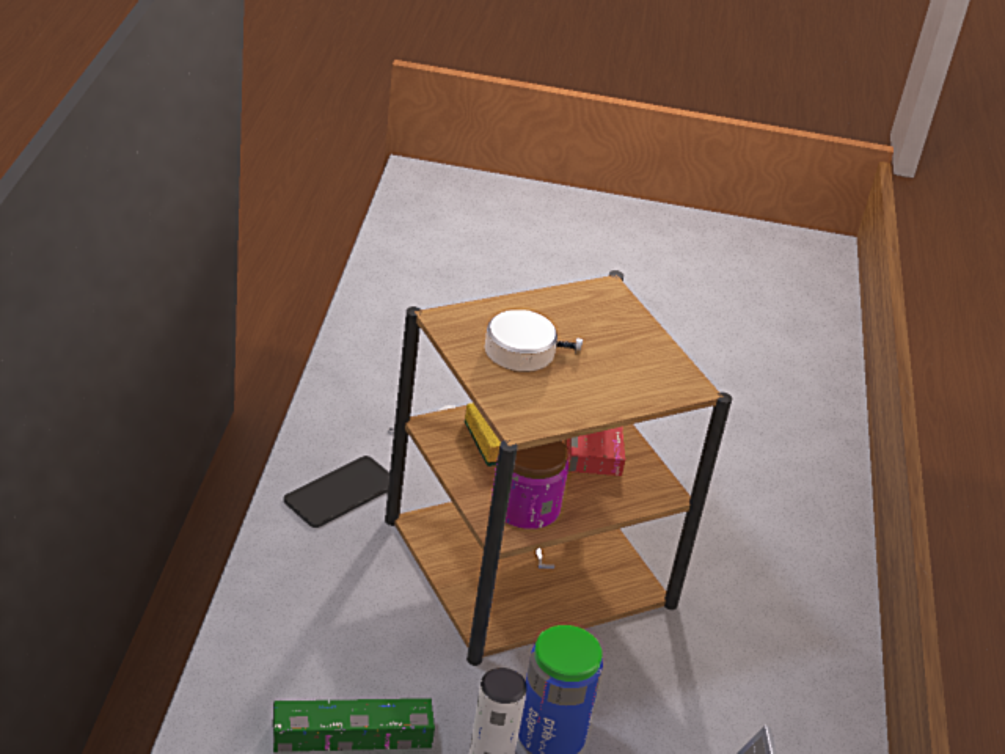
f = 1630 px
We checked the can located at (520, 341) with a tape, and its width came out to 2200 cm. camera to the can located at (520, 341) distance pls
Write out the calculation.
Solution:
2200 cm can't be right, so I'll go by the picture.
True size ≈ 8.4 cm
Edges: (486, 341), (556, 341)
Apparent size = 556 − 486 = 70 px
Distance = focal length × true size / apparent size = 1630 × 8.4 / 70 = 195.6 cm
